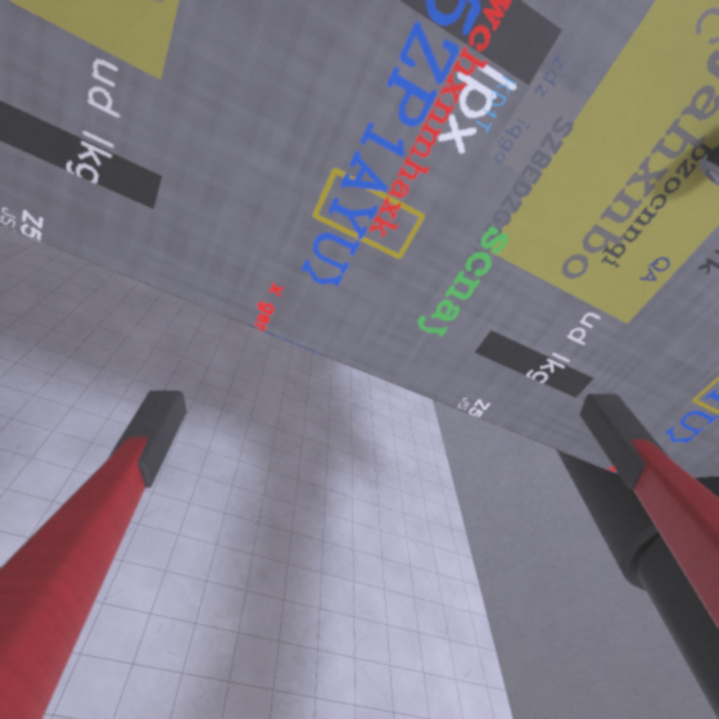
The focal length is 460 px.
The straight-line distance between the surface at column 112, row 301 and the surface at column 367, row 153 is 69 cm.
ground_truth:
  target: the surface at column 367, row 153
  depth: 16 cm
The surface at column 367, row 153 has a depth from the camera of 16 cm.
